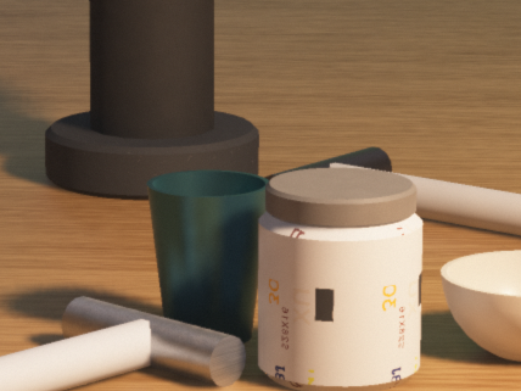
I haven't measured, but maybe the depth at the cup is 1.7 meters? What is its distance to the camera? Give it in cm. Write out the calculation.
True span ~ 5.5 cm
Endpoints: (154, 250), (257, 258)
Span in the image = sqrt((257 - 154)**2 + (258 - 250)**2) = 103 px
Focal length ~ 2920 px
Depth = focal length * true span / span in the image = 2920 * 5.5 / 103 = 155.9 cm
